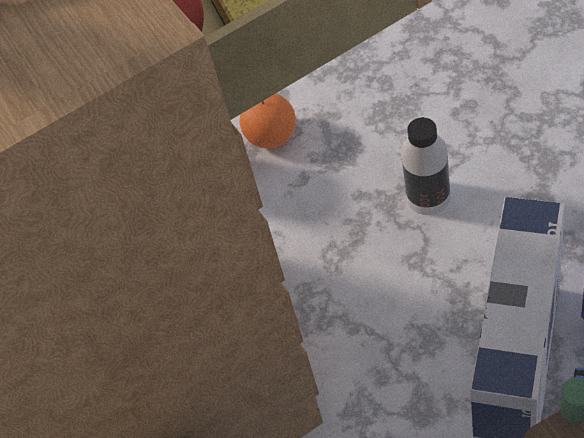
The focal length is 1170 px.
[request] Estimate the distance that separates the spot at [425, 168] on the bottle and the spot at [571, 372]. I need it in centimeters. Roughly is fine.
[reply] about 25 centimeters
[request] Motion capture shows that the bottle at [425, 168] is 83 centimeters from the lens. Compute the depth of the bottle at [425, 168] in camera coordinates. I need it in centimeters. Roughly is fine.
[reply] 83 centimeters
